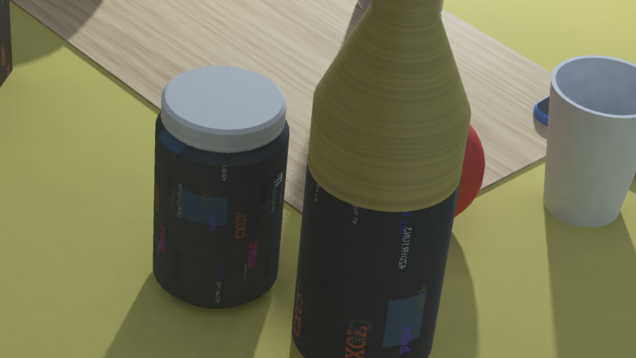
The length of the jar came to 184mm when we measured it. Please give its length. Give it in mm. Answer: 184mm
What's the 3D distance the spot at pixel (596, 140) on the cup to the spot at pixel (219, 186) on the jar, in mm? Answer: 333mm
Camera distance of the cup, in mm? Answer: 1266mm
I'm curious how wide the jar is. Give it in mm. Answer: 96mm
